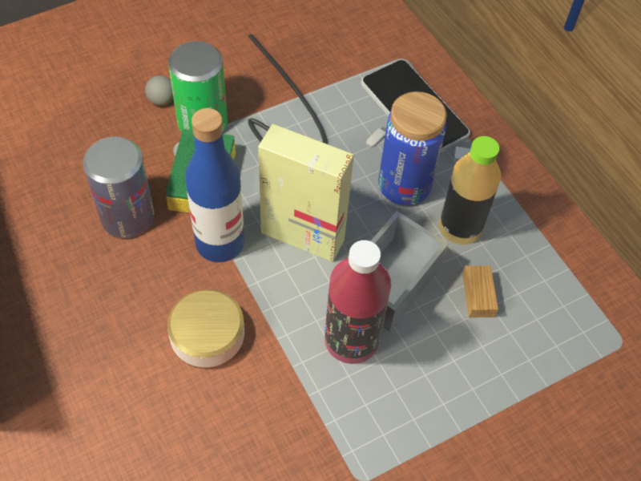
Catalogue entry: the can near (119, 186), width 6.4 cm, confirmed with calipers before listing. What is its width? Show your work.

Actual span = 6.4 cm (as stated)
So the width is 6.4 cm.
